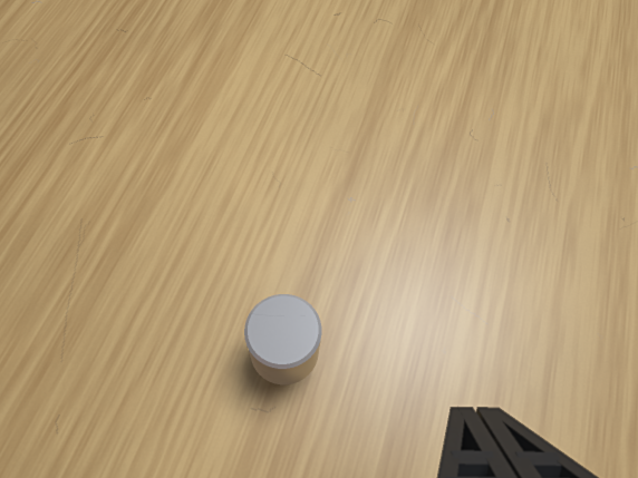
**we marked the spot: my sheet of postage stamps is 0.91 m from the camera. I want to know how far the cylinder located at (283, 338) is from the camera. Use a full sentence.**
The distance from the camera to the cylinder located at (283, 338) is 0.155 m.

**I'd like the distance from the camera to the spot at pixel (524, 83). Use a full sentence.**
The spot at pixel (524, 83) is at a depth of 0.24 m.

